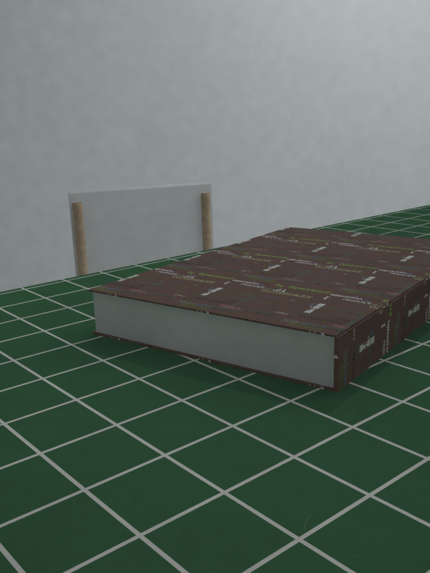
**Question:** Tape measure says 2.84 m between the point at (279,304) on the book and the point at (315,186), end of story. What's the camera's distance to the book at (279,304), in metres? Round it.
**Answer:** 0.41 m from the camera.

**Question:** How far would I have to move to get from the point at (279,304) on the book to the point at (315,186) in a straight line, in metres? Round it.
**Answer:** 2.84 m, going by the figure you gave.

